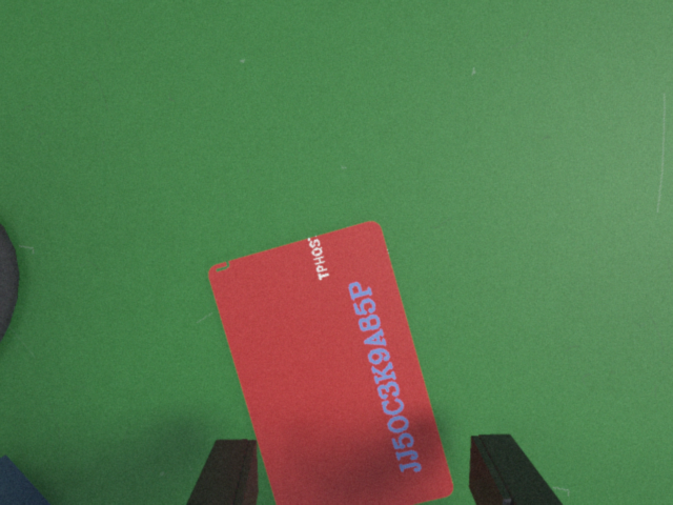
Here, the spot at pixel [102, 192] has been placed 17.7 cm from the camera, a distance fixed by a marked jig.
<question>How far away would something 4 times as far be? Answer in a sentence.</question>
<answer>That comes to 70.8 cm.</answer>
